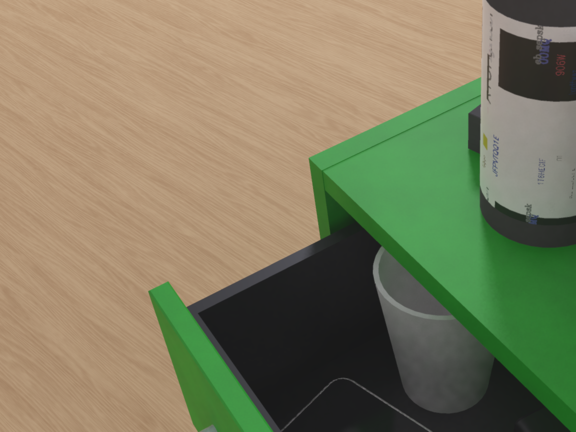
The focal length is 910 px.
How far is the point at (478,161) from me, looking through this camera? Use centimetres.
50.1
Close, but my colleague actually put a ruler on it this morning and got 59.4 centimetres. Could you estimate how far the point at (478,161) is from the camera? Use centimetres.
59.4
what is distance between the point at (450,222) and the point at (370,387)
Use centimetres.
17.3
